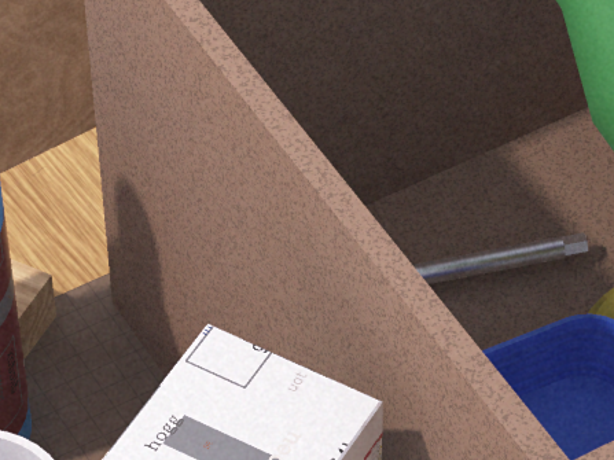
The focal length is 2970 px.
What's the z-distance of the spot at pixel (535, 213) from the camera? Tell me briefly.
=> Somewhere near 120.1 centimeters.
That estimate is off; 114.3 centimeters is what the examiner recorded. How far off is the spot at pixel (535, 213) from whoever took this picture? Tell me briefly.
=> Depth: 114.3 centimeters.
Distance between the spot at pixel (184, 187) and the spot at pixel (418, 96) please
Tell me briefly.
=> Straight line: 16.1 centimeters.
